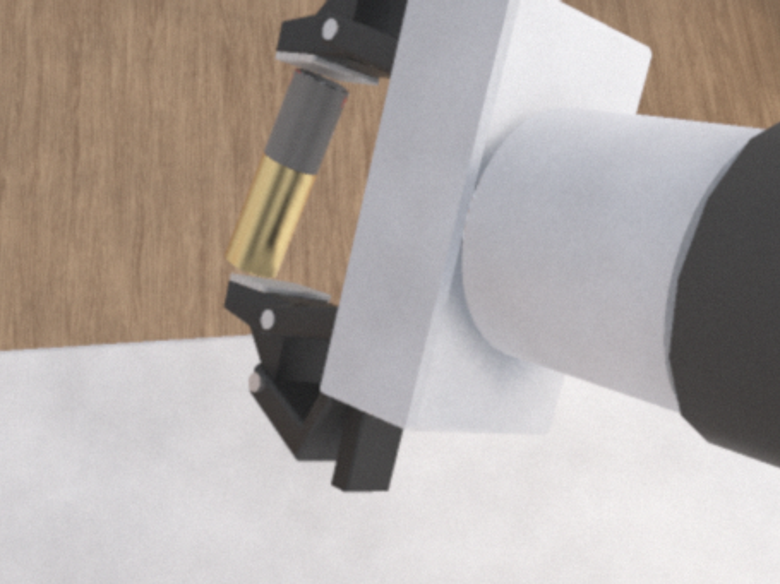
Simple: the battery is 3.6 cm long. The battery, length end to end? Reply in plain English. It's 3.6 cm.
